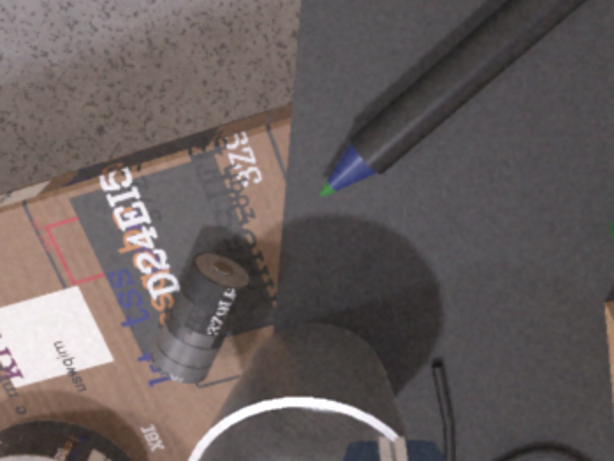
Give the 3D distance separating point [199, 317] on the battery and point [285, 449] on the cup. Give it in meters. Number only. 0.081
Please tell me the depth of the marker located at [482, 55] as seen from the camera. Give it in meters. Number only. 0.312
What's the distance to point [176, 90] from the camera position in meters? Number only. 1.092
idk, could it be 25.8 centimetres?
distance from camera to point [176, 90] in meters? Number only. 1.092
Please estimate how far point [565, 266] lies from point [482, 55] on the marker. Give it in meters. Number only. 0.102
